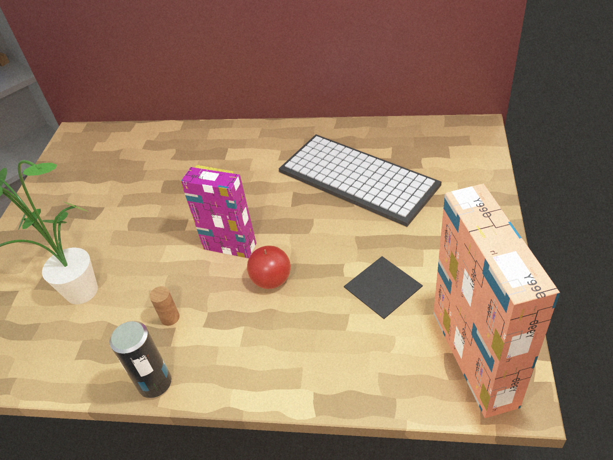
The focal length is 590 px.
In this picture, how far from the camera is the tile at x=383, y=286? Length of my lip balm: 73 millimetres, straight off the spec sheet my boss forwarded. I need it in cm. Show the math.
Actual size ≈ 9.0 cm
Edge pixels: (363, 270), (403, 302)
Size in the image = √((403 - 363)² + (302 - 270)²) = 51 px
Depth = focal length × actual size / size in the image = 590 × 9.0 / 51 = 104.1 cm
